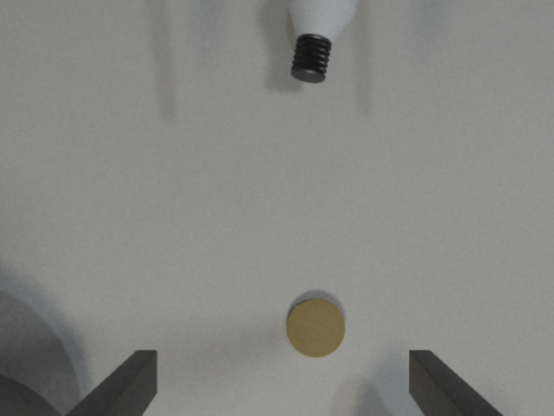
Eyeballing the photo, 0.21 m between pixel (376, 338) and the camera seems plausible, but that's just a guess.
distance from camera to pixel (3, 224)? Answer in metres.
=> Pixel (3, 224) has a depth from the camera of 0.17 m.
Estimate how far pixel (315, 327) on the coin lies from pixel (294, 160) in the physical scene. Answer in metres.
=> Measured in 3D, the distance from pixel (315, 327) on the coin to pixel (294, 160) is 0.07 m.
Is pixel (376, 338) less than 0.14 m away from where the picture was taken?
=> no
